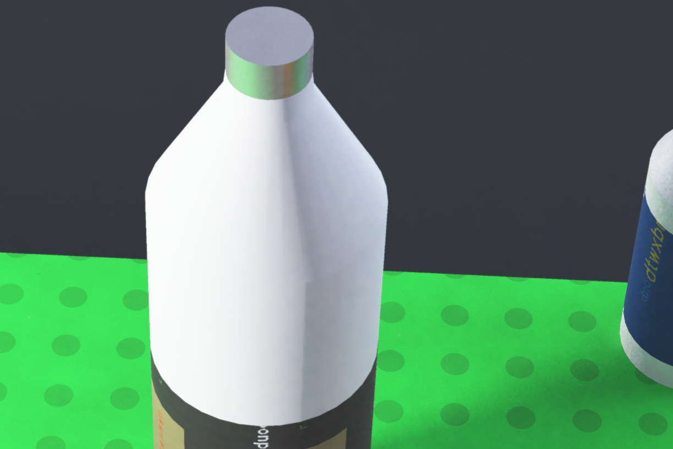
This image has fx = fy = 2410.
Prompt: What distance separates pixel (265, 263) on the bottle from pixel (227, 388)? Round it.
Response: It's about 7 cm.

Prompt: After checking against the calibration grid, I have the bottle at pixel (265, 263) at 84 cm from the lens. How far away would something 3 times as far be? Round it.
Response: That would be 252 cm.

